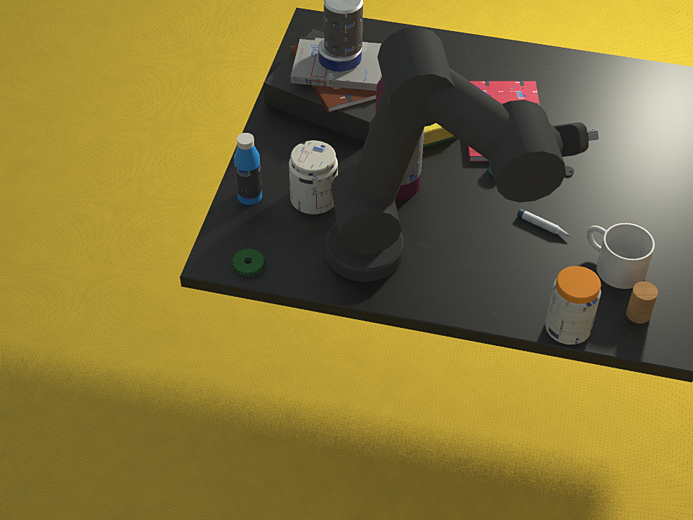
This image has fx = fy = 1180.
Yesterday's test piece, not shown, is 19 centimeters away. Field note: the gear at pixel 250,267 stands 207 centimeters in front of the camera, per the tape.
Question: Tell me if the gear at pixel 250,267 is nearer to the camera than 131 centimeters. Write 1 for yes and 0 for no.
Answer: 0

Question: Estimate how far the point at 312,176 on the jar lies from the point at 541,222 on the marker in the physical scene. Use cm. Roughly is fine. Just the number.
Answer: 42

